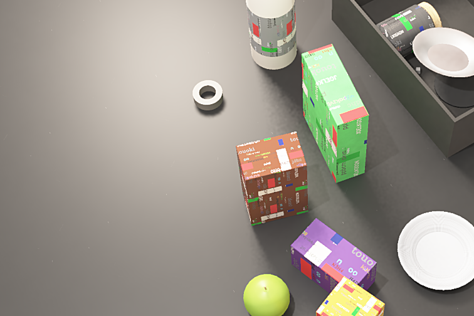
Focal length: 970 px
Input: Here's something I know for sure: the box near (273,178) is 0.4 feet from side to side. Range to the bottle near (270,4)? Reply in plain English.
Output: The camera is separated from the bottle near (270,4) by 6.2 feet.
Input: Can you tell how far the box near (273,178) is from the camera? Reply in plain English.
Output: The range from the camera to the box near (273,178) is 5.8 feet.
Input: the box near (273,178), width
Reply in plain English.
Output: The true width of the box near (273,178) is 0.4 feet.
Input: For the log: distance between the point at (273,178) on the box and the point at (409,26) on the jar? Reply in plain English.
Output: The direct distance between the point at (273,178) on the box and the point at (409,26) on the jar works out to 1.6 feet.
